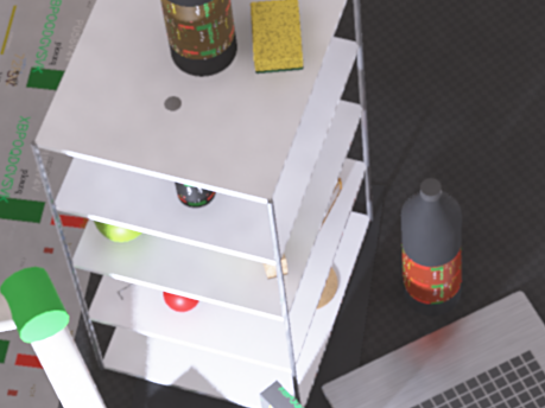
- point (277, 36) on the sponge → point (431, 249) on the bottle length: 0.51 m
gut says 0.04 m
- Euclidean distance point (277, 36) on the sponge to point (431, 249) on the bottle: 0.51 m
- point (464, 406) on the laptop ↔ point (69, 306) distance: 1.14 m
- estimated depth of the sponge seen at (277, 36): 2.9 m
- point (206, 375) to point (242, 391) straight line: 0.06 m
